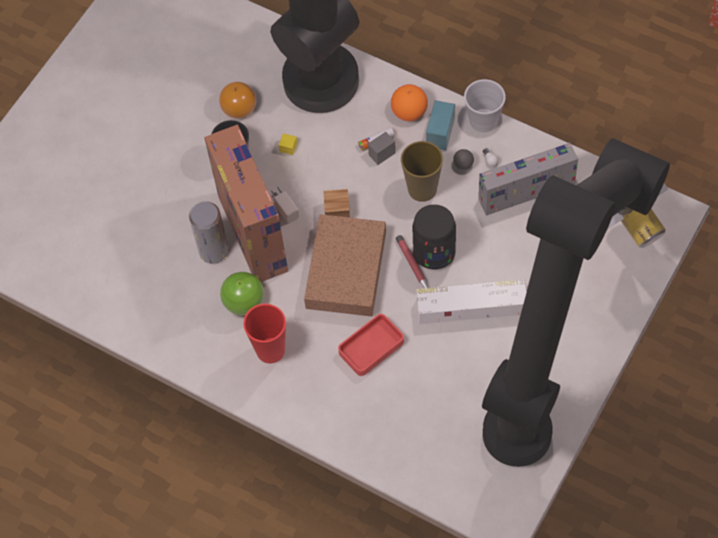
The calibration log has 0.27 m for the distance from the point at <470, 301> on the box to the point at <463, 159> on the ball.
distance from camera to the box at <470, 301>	2.67 m
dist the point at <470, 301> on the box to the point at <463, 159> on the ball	0.27 m
